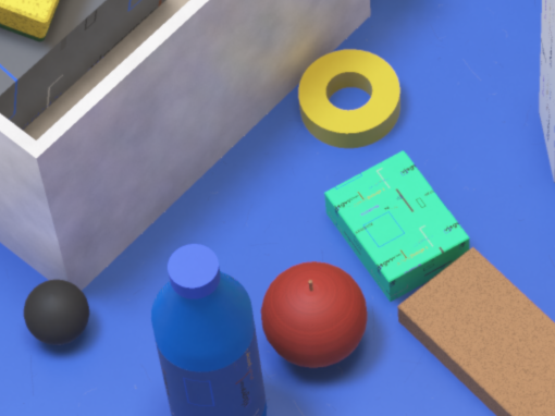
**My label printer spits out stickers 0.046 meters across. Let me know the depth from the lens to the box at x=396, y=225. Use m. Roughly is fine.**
1.8 meters, roughly.

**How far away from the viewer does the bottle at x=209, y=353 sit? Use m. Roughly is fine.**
Looks like 1.6 meters.

